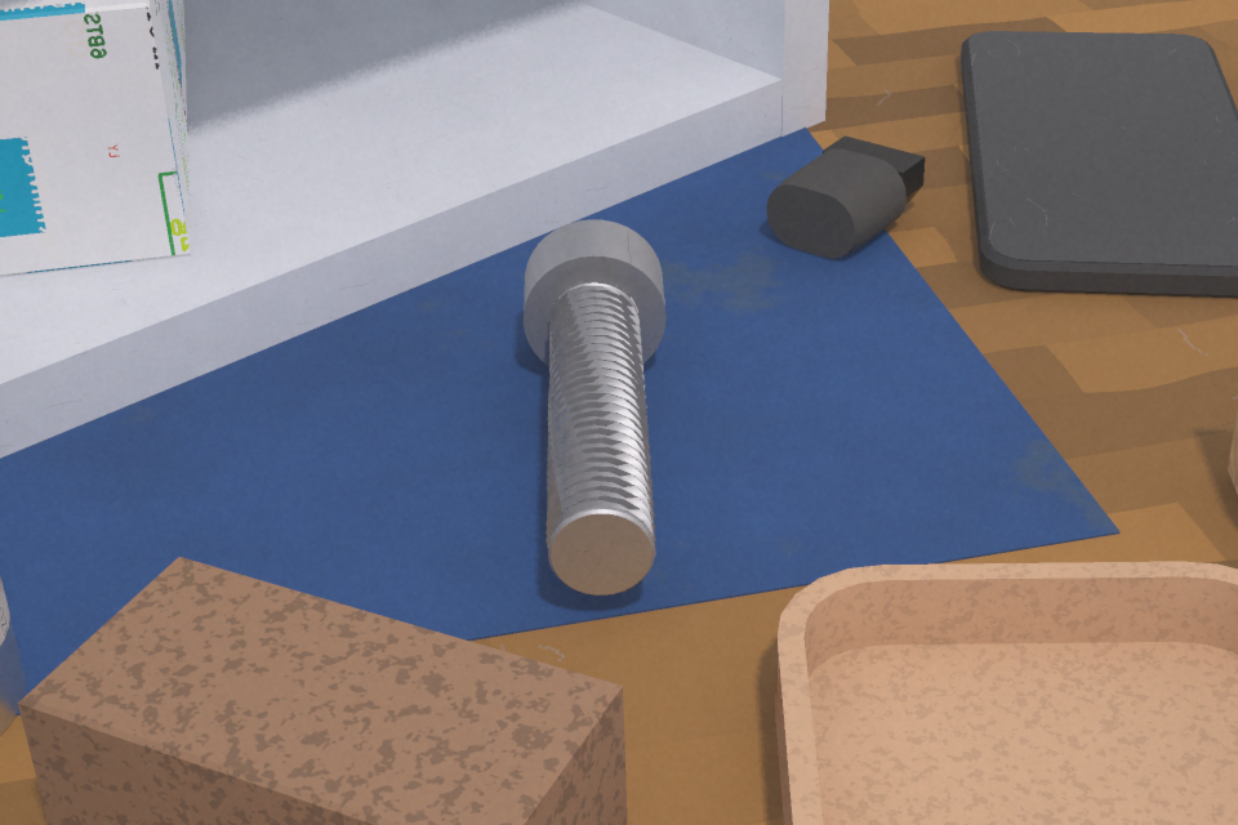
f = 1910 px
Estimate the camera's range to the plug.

About 45.7 cm

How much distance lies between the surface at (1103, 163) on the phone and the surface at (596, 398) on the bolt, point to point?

About 18.8 cm

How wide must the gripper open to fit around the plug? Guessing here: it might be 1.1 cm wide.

About 2.5 cm

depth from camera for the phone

About 49 cm

